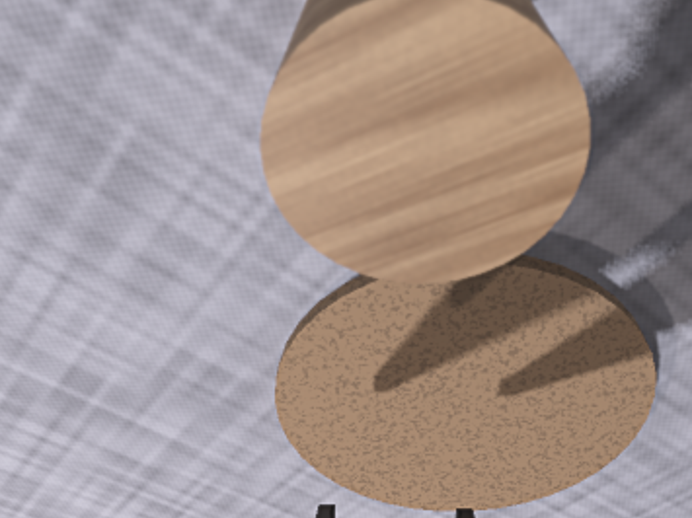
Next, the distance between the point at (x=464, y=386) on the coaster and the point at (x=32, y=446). About 11.5 cm.
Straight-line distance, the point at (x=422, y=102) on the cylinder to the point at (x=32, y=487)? About 18 cm.
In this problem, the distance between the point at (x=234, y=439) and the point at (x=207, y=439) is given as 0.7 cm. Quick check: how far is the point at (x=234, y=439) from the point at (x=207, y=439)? 0.7 cm.
